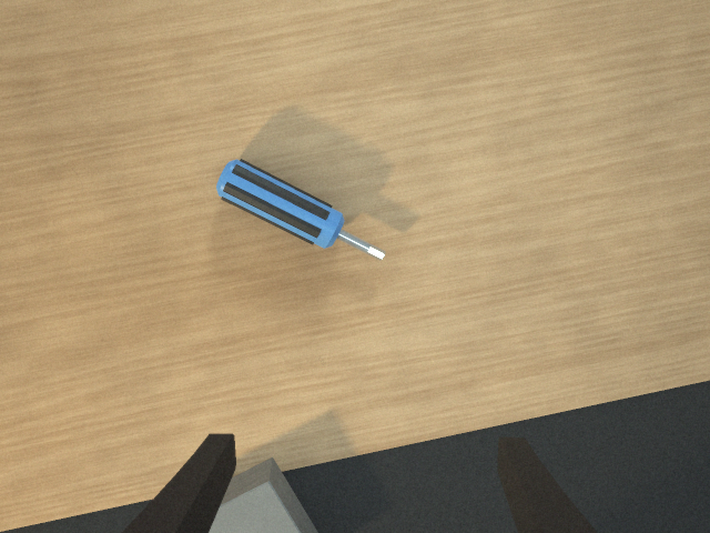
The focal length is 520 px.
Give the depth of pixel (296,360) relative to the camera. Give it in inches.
13
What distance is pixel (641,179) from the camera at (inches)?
12.8
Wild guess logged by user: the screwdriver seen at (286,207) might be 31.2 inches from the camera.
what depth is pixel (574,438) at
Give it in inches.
14
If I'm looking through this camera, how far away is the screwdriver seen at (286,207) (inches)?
11.4
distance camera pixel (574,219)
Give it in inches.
12.9
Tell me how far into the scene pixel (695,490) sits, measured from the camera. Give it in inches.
14.6
